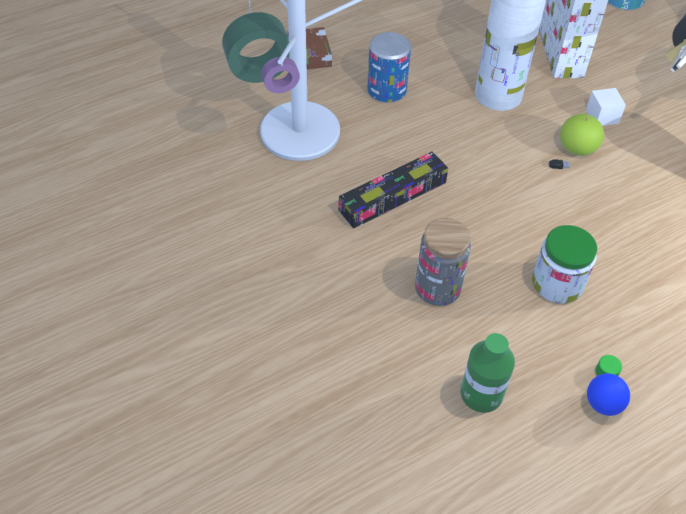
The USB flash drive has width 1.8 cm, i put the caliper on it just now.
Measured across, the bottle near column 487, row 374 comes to 5.6 cm.
